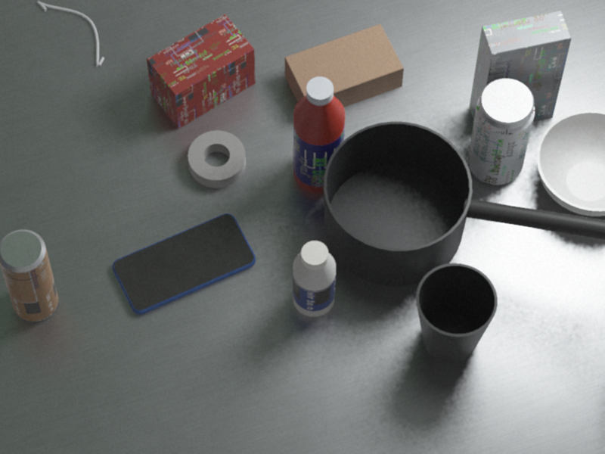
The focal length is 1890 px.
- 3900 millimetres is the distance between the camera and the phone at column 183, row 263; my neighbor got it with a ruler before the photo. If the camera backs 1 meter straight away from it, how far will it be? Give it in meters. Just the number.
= 4.9
